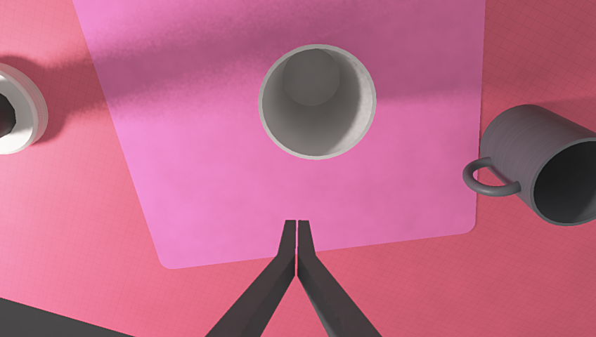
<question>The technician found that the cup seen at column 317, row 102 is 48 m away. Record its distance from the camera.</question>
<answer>About 0.413 m, going by the photo. Is 48 m a typo?</answer>
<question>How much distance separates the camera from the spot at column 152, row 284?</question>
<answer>0.51 m</answer>
